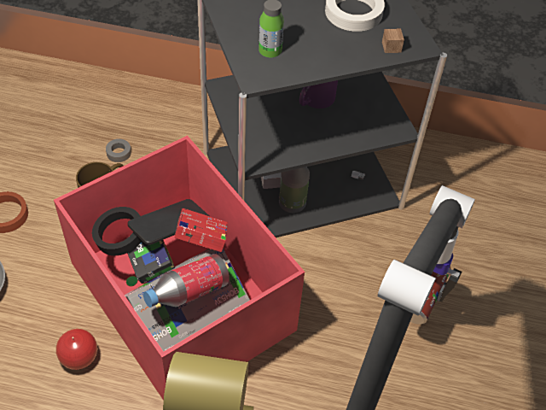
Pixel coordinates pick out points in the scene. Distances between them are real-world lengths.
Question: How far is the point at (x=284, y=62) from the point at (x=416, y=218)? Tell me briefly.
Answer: They're about 0.56 m apart.

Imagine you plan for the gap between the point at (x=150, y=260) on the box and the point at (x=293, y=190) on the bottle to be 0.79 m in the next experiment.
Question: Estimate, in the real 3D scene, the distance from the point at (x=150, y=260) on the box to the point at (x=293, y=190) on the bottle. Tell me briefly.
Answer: That's roughly 0.36 m.

